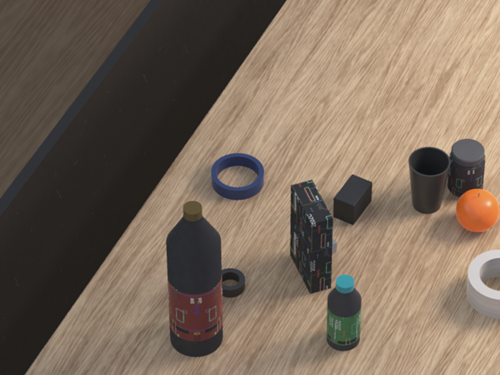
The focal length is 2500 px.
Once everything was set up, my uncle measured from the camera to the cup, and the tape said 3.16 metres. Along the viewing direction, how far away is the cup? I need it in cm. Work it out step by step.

Depth ≈ 316.0 cm, as given
So the depth is 316.0 cm.
